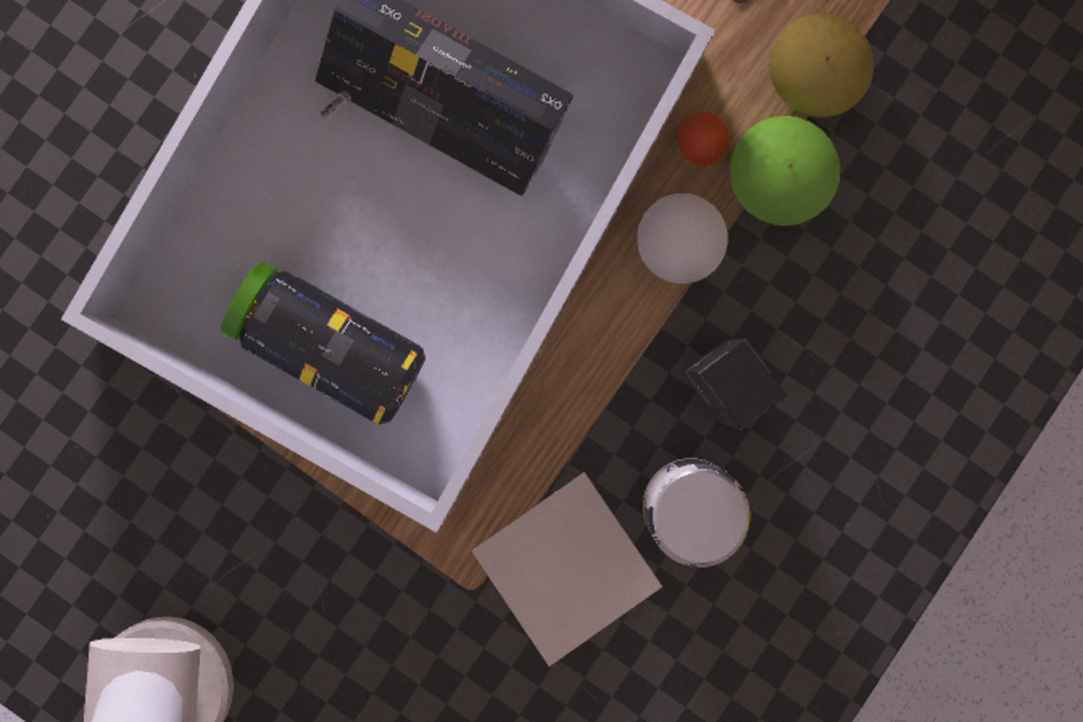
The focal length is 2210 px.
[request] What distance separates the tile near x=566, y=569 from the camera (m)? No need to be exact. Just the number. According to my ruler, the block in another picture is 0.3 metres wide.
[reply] 1.6
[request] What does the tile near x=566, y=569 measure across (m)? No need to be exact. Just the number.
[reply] 0.1
